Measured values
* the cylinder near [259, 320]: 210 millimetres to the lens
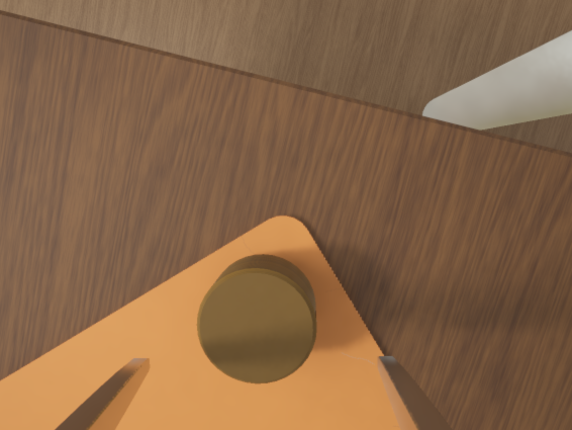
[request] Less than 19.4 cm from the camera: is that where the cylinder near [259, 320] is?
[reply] No
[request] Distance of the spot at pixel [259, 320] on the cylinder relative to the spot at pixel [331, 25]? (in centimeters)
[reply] 126.6
